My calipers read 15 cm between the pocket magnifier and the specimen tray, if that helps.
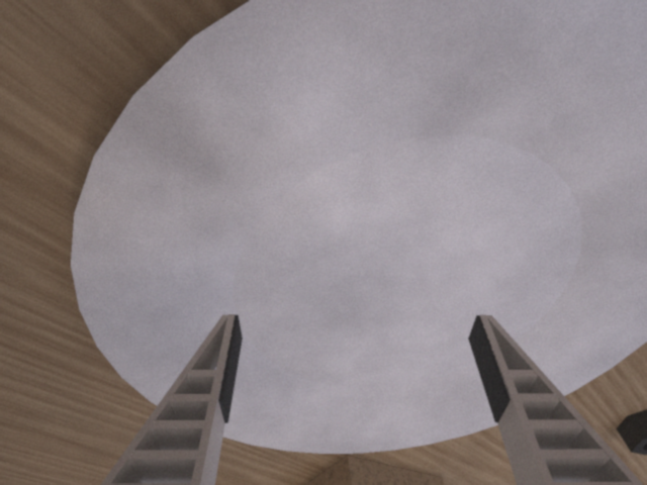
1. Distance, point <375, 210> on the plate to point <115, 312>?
Approx. 10 cm.
